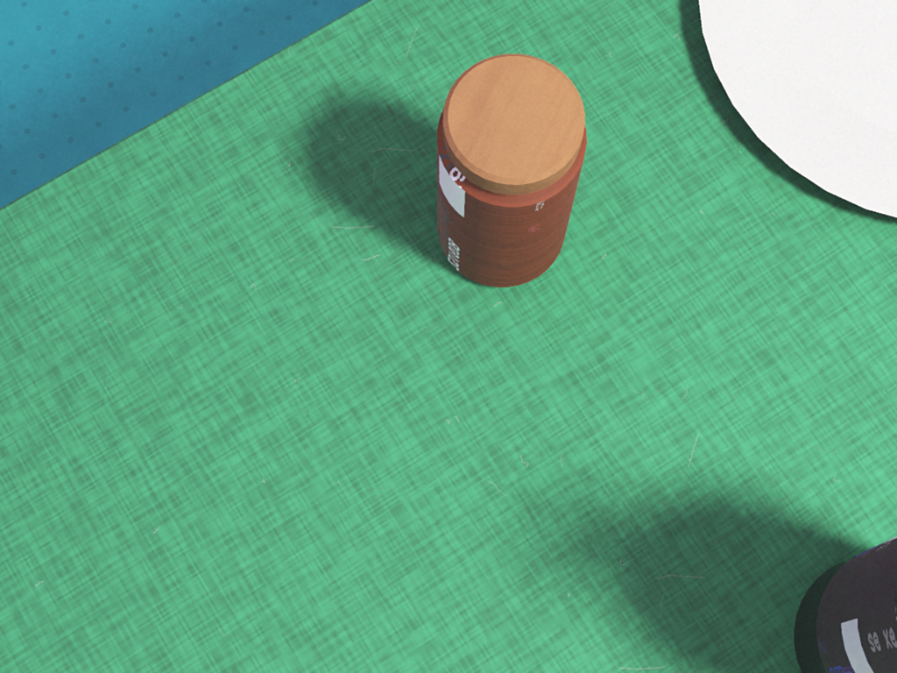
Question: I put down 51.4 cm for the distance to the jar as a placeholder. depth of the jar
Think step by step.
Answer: Real size ≈ 5.8 cm
Edges: (437, 170), (580, 170)
Apparent size = 580 - 437 = 143 px
Focal length ≈ 1440 px
Distance from the camera = focal length · real size / apparent size = 1440 · 5.8 / 143 = 58.4 cm
